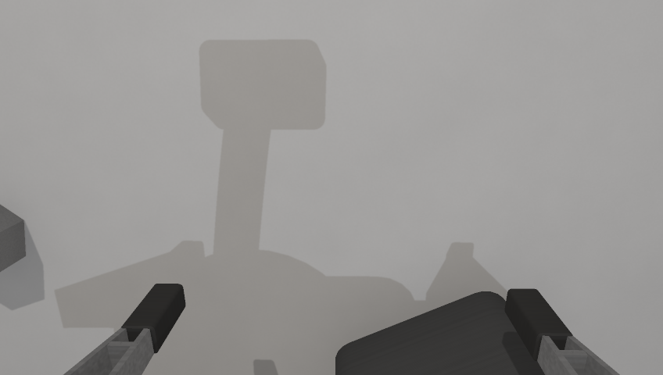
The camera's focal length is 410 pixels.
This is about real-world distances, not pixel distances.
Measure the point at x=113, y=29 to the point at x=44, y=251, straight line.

I get 10.9 cm.

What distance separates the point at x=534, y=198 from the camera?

Close to 18 cm.

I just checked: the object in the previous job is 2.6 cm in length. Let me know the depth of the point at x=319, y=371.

It's roughly 20.9 cm from the lens.

